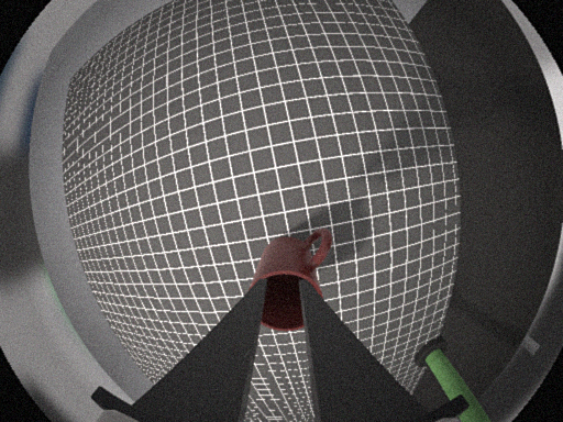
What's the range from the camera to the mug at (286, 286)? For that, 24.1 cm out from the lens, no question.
24.1 cm

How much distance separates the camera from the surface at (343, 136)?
approximately 22.4 cm

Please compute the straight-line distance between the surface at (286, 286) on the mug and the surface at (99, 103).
approximately 49.3 cm

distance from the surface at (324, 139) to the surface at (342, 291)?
approximately 21.2 cm

